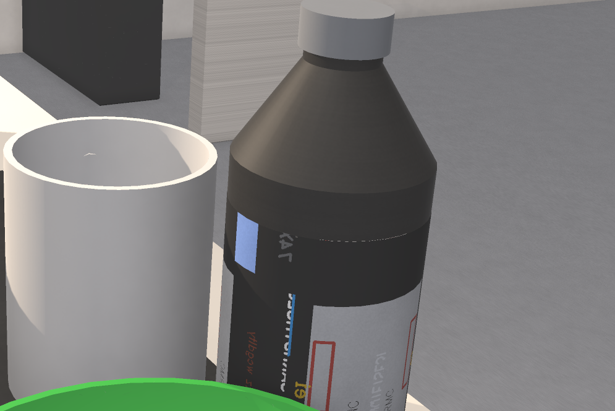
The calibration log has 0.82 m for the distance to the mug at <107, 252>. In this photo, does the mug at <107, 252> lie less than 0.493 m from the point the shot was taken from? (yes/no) No
